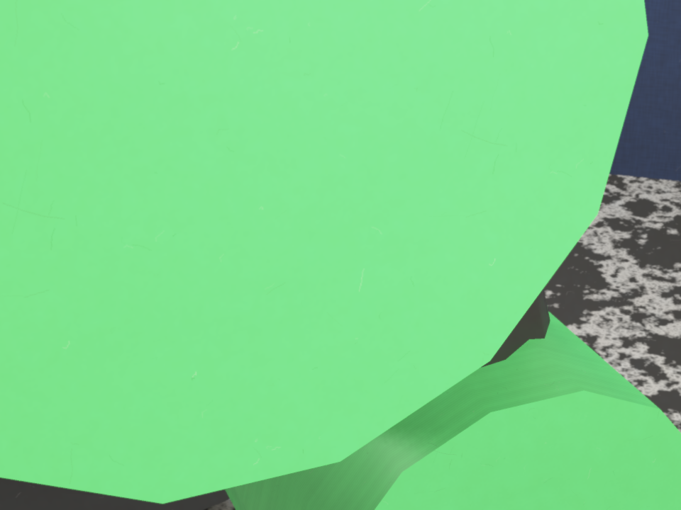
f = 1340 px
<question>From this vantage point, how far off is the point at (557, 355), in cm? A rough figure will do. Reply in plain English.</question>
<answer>Somewhere near 31 cm.</answer>
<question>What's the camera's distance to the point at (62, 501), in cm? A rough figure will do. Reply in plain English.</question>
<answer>Close to 60 cm.</answer>
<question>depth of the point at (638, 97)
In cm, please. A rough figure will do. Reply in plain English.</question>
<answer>About 120 cm from the camera.</answer>
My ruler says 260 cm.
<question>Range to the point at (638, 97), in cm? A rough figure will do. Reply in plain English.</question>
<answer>You said it's 260 cm.</answer>
